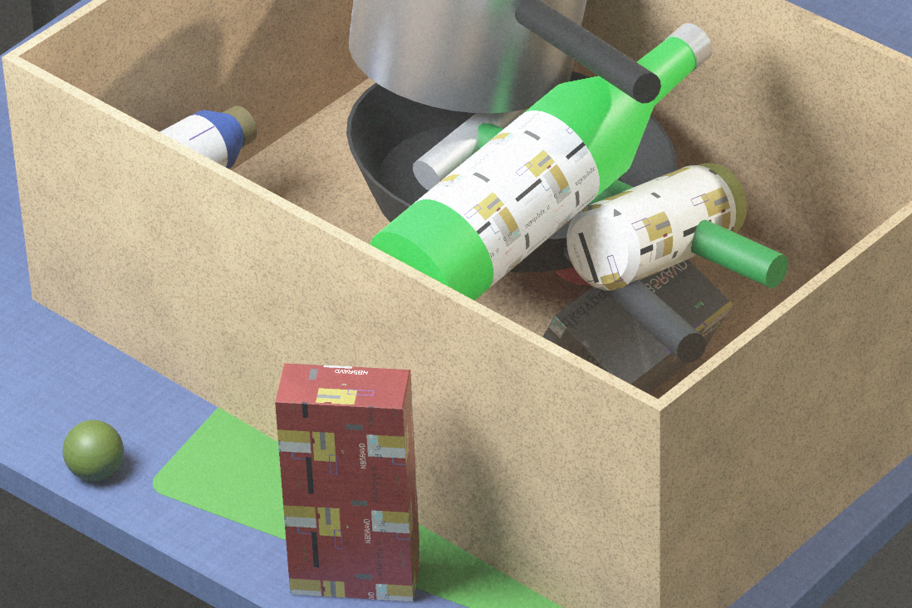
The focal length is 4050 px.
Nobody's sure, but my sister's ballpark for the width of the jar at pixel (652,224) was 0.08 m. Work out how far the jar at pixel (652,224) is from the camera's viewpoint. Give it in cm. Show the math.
Actual span: about 5.9 cm
Edges: (640, 185), (674, 264)
Apparent span = sqrt((674 - 640)^2 + (264 - 185)^2) = 86 px
Depth = focal length * actual span / apparent span = 4050 * 5.9 / 86 = 277.8 cm
